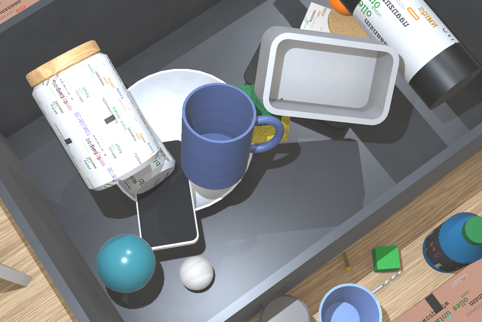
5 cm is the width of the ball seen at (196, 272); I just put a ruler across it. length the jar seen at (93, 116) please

About 16.5 cm.

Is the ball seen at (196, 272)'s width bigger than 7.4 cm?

No.

